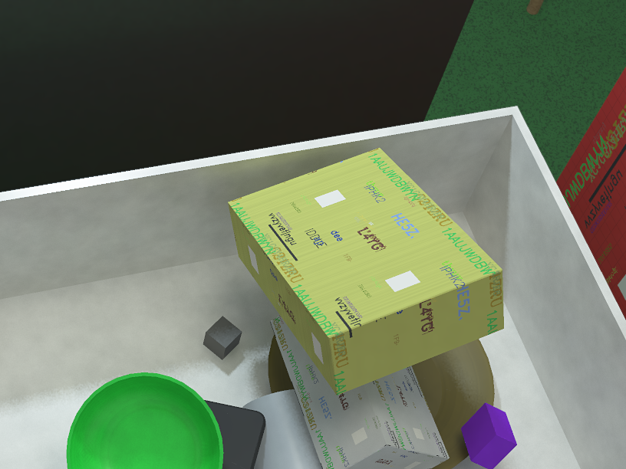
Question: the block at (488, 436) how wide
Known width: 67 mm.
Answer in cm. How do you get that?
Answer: Actual size = 6.7 cm, as given
So the width is 6.7 cm.
